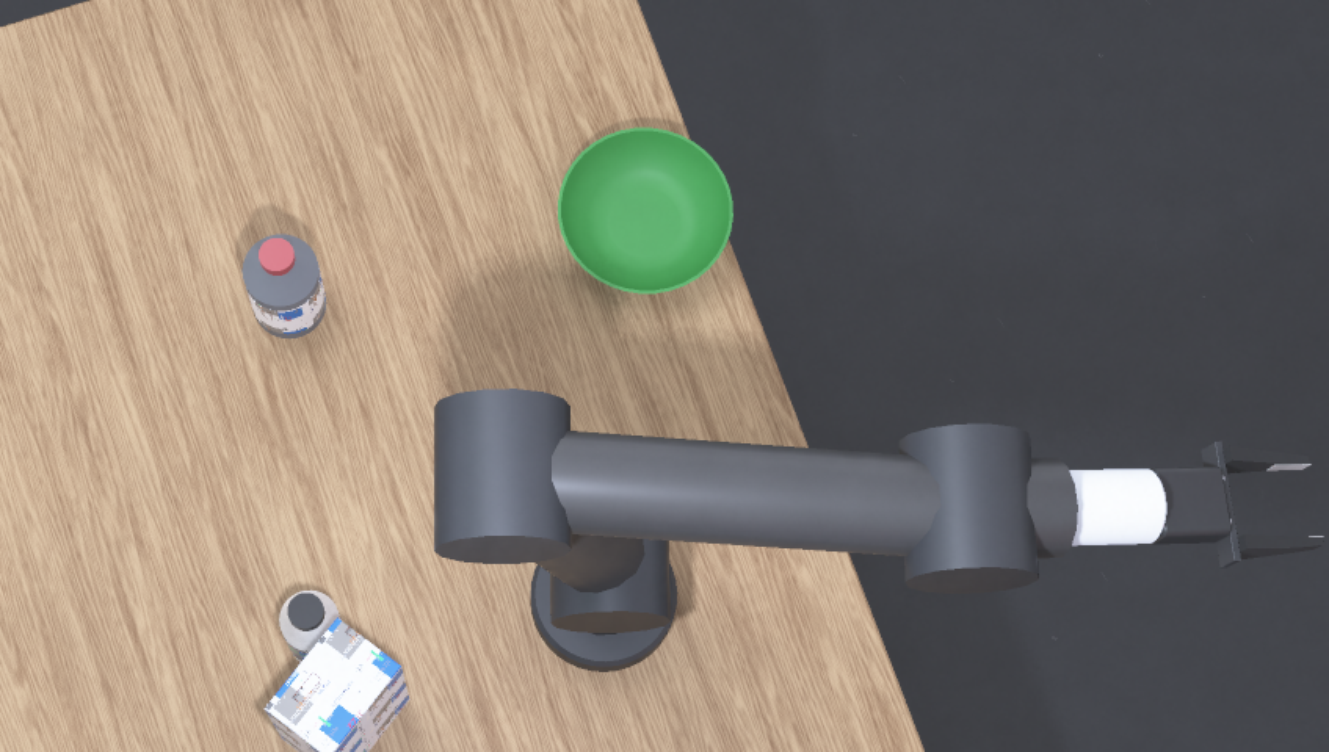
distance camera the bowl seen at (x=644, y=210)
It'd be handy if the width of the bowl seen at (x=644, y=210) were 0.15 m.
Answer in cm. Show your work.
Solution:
True size ≈ 15.7 cm
Edges: (558, 210), (732, 210)
Apparent size = 732 − 558 = 174 px
Focal length ≈ 2710 px
Depth = focal length × true size / apparent size = 2710 × 15.7 / 174 = 244.5 cm
